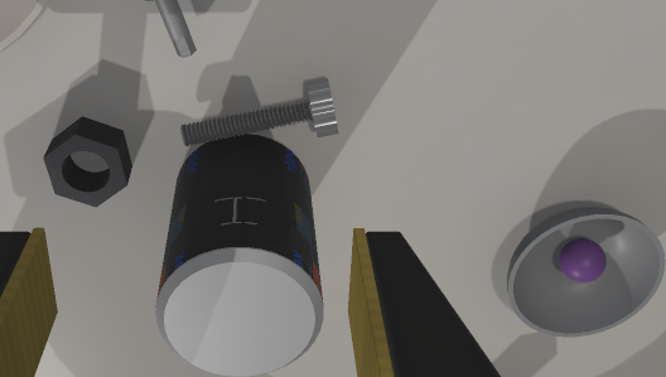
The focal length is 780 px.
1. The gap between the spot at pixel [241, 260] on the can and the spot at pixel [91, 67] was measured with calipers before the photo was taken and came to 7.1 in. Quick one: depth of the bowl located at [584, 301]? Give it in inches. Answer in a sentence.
The bowl located at [584, 301] has a depth from the camera of 24.5 in.
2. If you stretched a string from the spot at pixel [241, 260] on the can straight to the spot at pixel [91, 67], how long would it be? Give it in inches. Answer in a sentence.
From the spot at pixel [241, 260] on the can to the spot at pixel [91, 67] it is 7.1 in.
